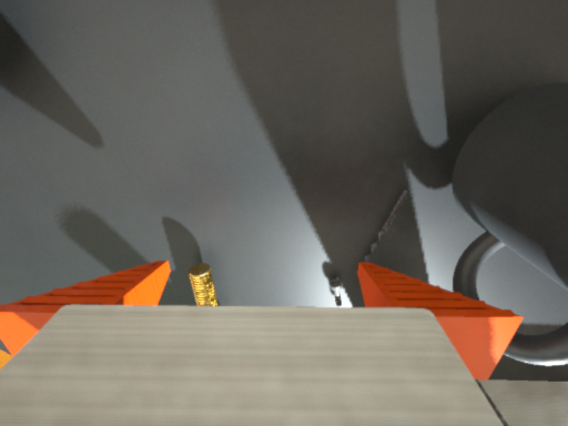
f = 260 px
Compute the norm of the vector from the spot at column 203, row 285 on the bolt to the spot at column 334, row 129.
11 centimetres
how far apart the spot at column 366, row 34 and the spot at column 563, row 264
11 centimetres
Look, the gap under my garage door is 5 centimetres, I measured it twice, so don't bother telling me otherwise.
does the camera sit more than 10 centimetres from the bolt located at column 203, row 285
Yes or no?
yes
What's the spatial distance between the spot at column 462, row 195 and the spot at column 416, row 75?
6 centimetres
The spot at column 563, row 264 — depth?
9 centimetres
